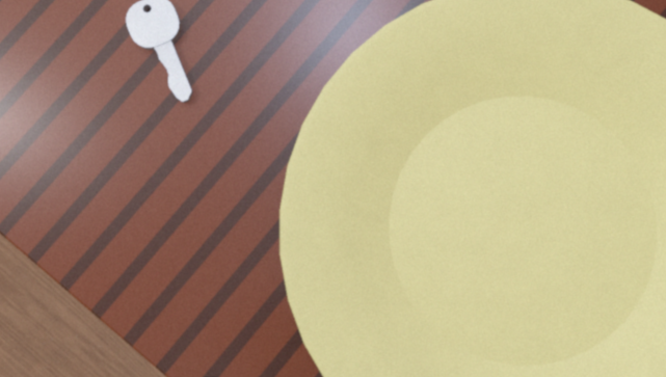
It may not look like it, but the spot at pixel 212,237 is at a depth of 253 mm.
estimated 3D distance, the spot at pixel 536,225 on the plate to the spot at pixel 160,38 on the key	245 mm
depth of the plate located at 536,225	231 mm
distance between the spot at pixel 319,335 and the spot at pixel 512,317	108 mm
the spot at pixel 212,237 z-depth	253 mm
